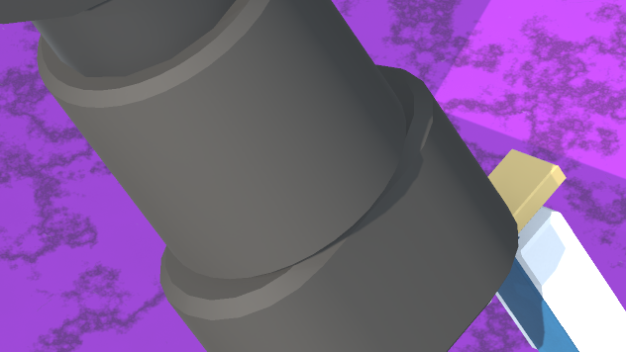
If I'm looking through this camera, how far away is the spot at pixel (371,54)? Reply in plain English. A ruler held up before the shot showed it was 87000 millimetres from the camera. About 2513 millimetres, going by the photo. Is 87000 millimetres a typo?
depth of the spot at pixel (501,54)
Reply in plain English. The depth is 2509 millimetres.
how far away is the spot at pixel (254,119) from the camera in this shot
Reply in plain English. 984 millimetres from the camera.
